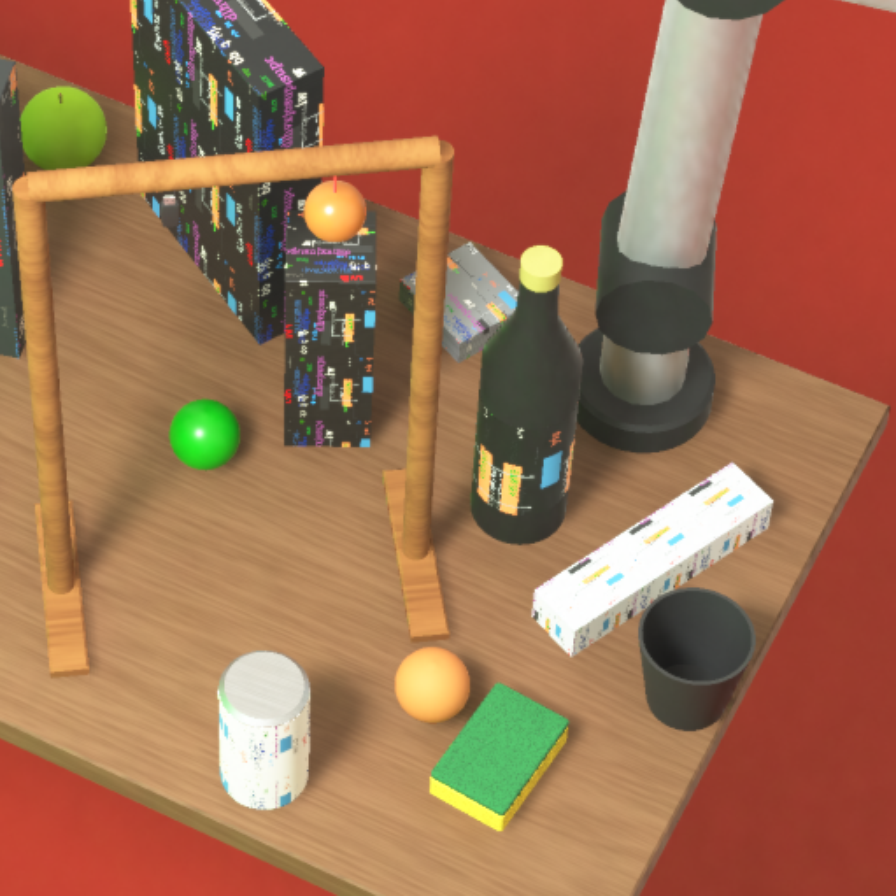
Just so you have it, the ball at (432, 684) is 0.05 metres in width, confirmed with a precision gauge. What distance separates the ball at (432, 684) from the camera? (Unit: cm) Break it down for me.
True span = 5.0 cm (from the question)
Edges: (395, 684), (469, 684)
Span in the image = 469 - 395 = 74 px
Focal length: about 3420 px
Depth = focal length * true span / span in the image = 3420 * 5.0 / 74 = 231.1 cm
